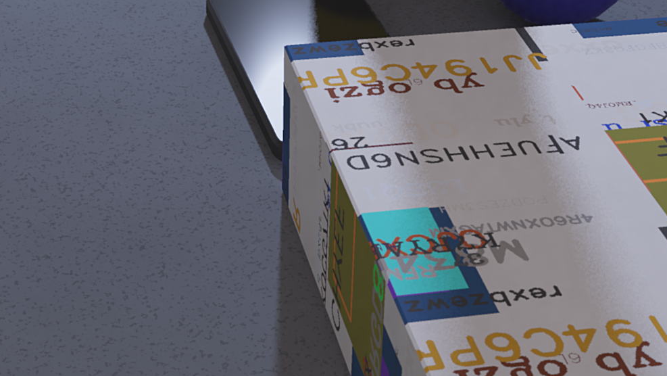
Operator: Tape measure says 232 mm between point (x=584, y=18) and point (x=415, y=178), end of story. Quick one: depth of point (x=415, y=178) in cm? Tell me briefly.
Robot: 47.5 cm from the camera.
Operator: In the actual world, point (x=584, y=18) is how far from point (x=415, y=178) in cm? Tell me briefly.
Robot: 23.2 cm
